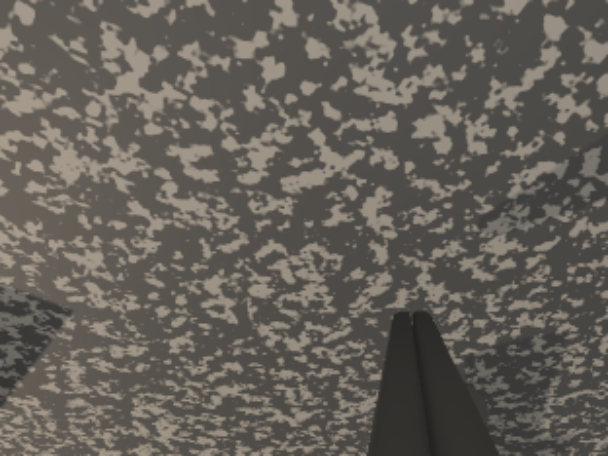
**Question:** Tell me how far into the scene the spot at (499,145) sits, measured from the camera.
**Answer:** Estimated at 0.117 m.

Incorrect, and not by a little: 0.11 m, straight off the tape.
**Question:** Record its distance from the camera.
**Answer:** The stated value is 0.11 m.

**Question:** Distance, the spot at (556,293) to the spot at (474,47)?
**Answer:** It comes to 0.082 m.

